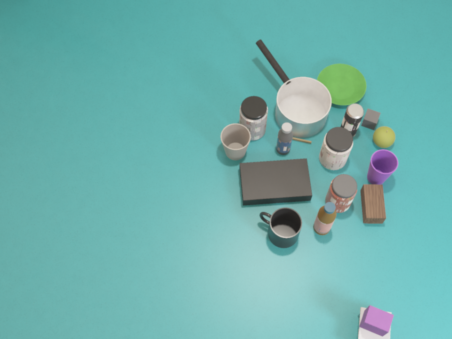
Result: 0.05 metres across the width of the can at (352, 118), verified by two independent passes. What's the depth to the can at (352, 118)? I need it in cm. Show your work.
Actual size ≈ 5.0 cm (as stated)
Opposite edges: (344, 116), (359, 122)
Apparent size = √((359 − 344)² + (122 − 116)²) = 16 px
Focal length ≈ 580 px
Distance = focal length × actual size ÷ apparent size = 580 × 5.0 ÷ 16 = 181.2 cm
